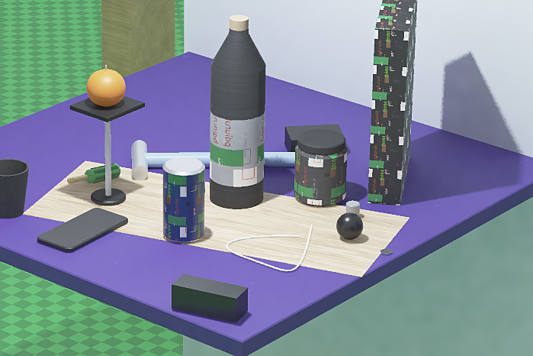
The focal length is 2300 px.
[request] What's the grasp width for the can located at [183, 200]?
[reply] Around 0.07 metres across.
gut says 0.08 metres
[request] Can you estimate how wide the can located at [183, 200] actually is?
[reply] Maybe 0.07 metres.
